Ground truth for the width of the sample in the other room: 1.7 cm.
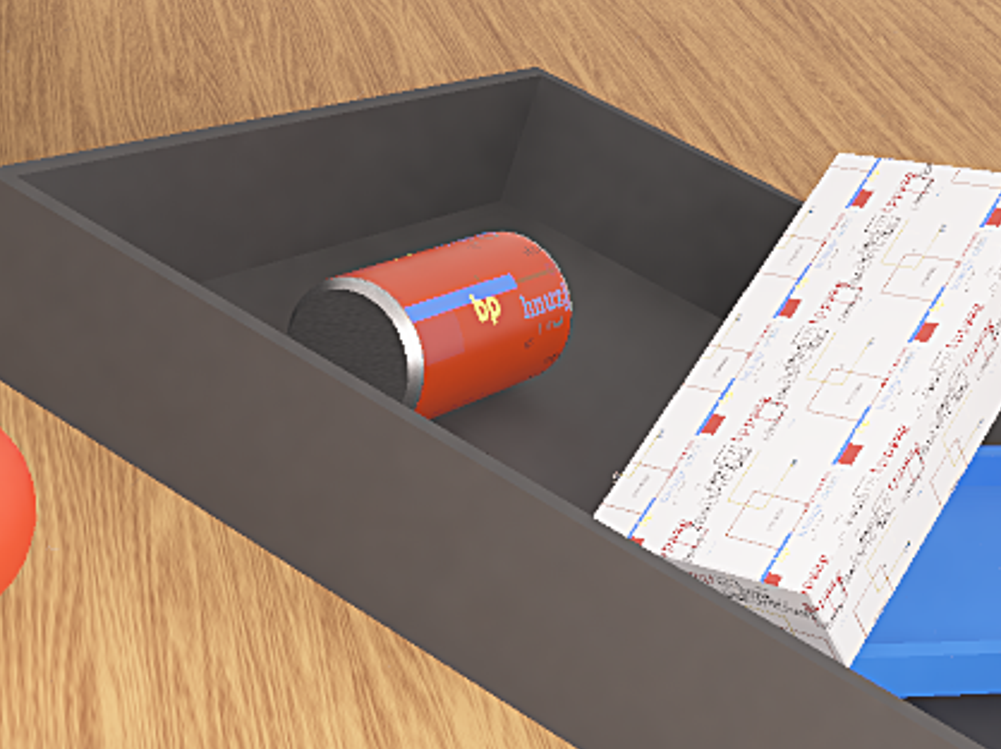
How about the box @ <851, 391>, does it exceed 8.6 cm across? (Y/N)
Y
